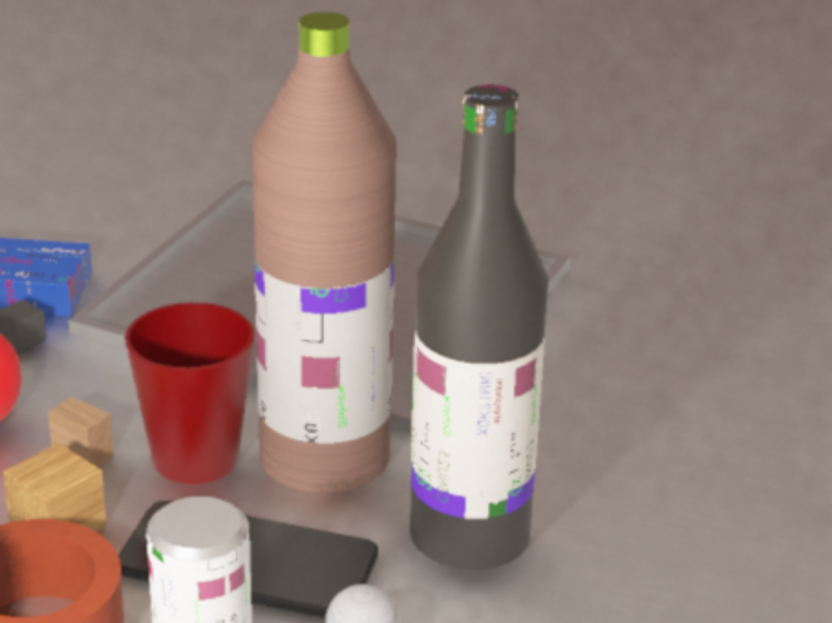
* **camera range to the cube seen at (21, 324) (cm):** 135
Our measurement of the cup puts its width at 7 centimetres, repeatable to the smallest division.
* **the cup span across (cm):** 7
